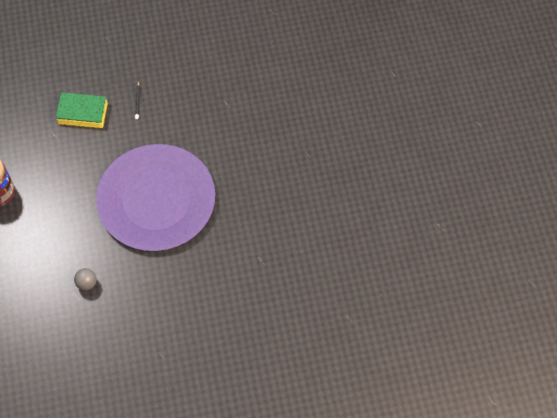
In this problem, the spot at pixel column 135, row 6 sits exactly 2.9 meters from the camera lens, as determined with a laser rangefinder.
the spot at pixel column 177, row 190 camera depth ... 2.7 meters
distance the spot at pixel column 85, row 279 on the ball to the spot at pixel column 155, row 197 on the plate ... 0.3 meters
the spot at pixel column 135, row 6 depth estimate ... 2.9 meters
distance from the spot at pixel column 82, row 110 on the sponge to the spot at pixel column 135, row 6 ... 0.4 meters
